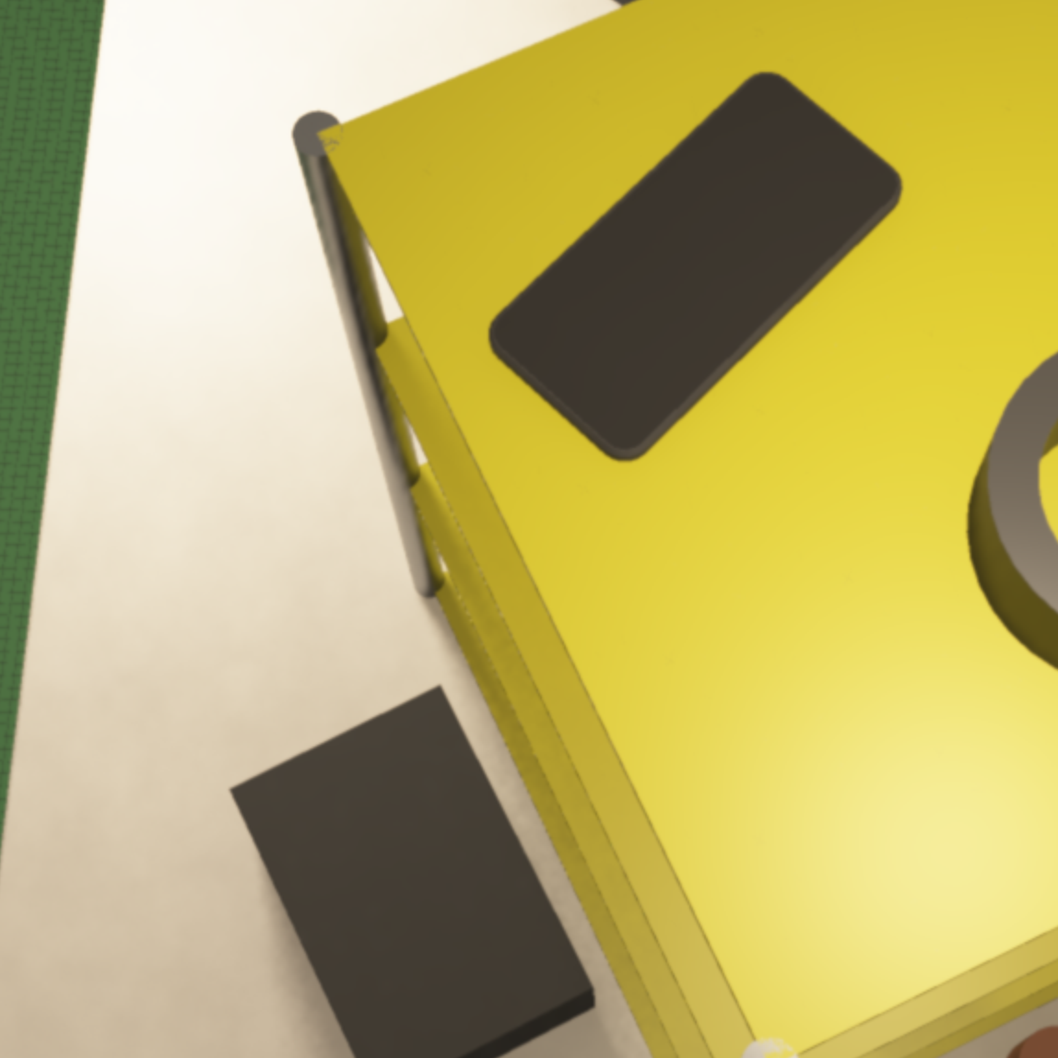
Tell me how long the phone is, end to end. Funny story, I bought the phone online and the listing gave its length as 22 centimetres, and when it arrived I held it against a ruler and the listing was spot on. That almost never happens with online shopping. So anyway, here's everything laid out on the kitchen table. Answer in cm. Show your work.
Real size = 22.0 cm (as stated)
Answer: 22.0 cm
